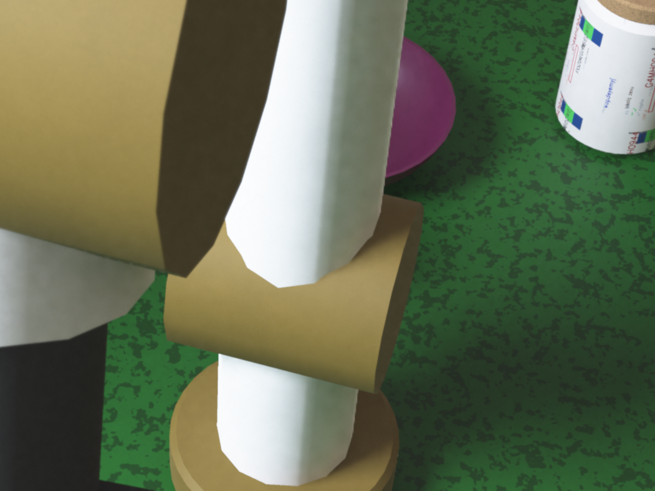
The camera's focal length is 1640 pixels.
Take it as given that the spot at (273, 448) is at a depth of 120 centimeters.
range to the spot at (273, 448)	120 centimeters
